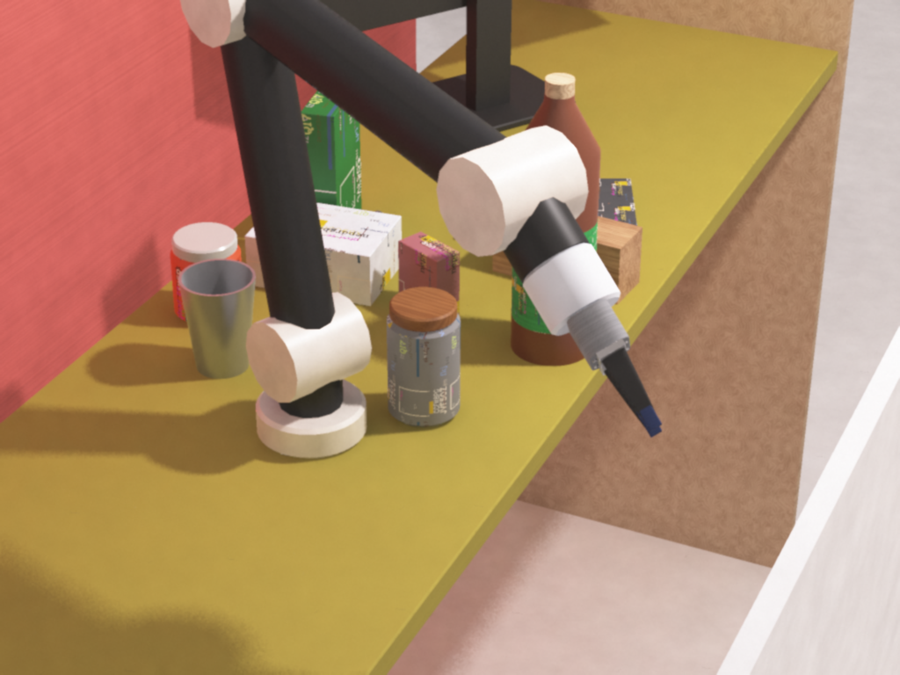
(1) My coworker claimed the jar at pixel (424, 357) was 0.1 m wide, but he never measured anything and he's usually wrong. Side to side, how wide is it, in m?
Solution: 0.07 m
